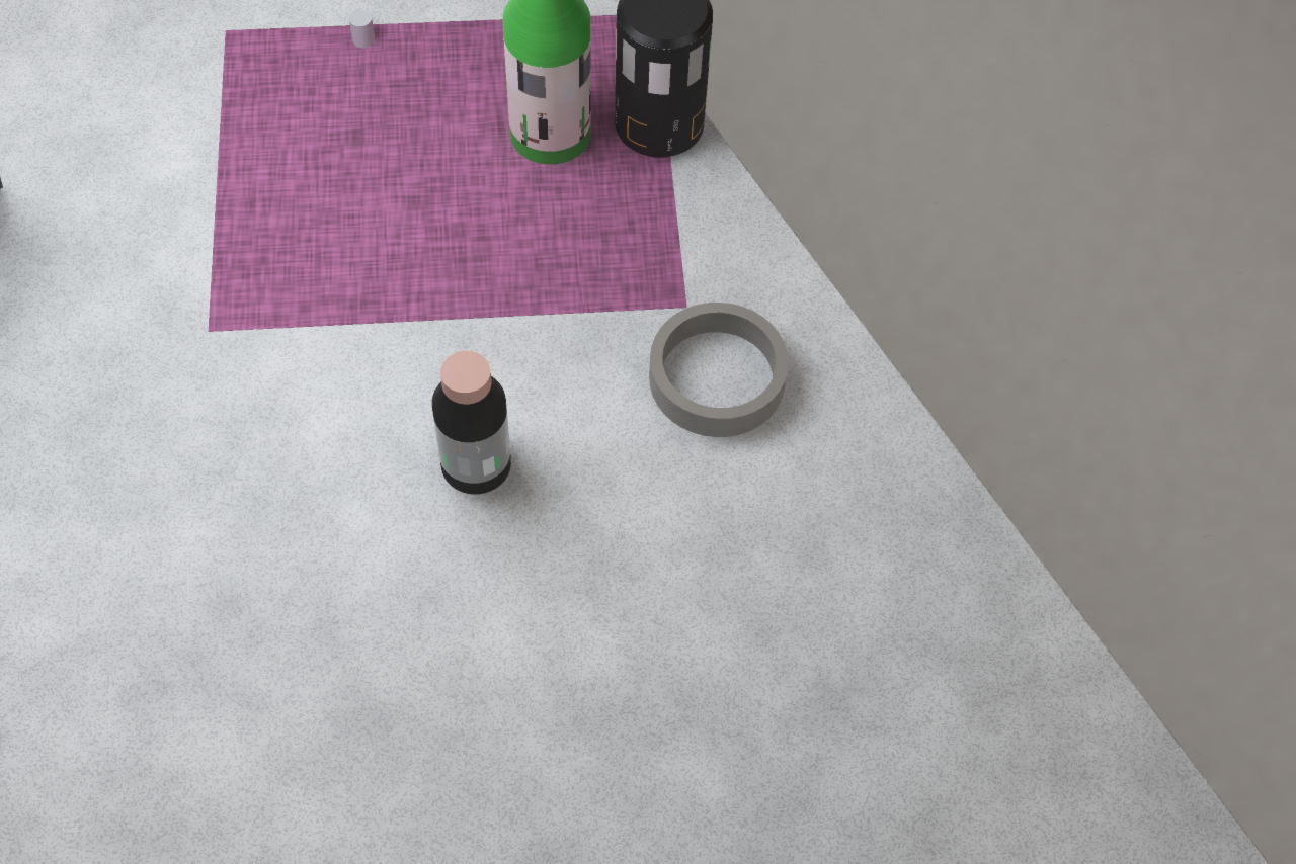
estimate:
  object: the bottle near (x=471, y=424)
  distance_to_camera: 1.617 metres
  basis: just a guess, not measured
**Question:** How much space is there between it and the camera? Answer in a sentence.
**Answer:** In camera coordinates, the bottle near (x=471, y=424) has a depth of 1.065 metres.

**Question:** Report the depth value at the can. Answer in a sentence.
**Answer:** The z-distance from the camera to the can is 1.201 metres.

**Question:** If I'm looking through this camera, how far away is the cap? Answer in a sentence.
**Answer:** Along the camera's viewing axis, the cap is 1.312 metres out.

